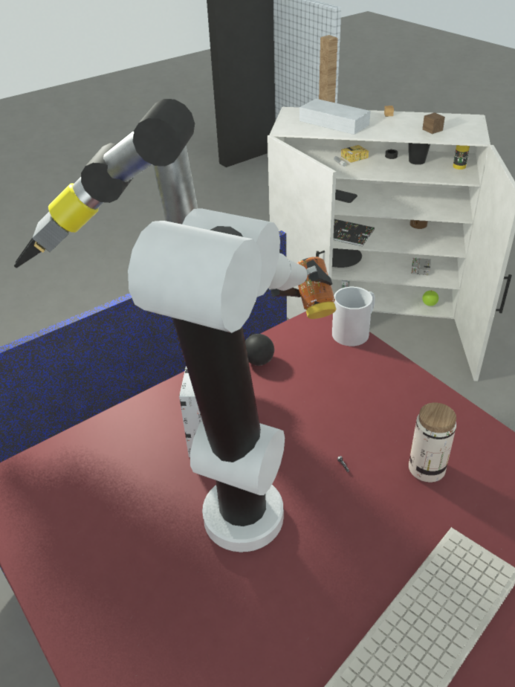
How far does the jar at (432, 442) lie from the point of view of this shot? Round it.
114 centimeters
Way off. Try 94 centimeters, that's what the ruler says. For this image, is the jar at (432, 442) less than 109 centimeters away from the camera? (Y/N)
Y
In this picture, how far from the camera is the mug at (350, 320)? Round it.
122 centimeters
